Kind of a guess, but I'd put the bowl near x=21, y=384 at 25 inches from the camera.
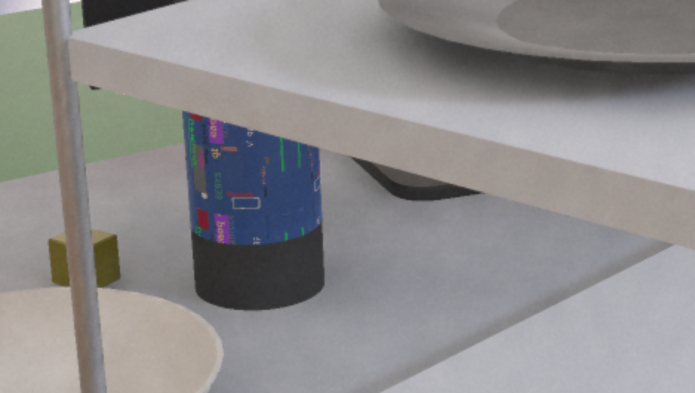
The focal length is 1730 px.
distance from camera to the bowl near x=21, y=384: 35 inches
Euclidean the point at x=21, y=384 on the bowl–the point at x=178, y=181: 13 inches
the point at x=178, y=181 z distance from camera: 47 inches
